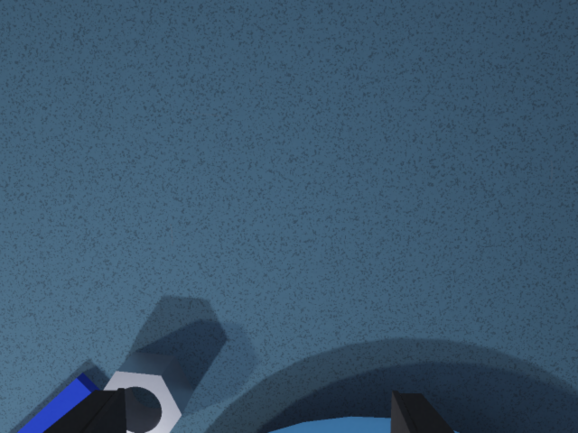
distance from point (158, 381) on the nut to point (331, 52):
17.8 cm.
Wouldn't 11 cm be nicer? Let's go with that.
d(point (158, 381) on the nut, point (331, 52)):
17.8 cm.
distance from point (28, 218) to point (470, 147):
22.6 cm.
